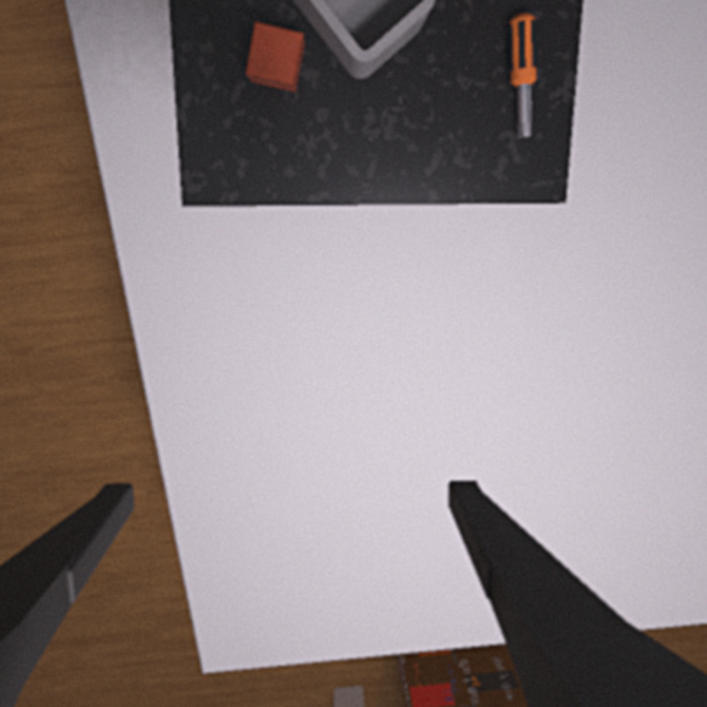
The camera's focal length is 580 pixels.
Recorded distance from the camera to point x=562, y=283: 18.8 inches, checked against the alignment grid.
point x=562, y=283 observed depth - 18.8 inches
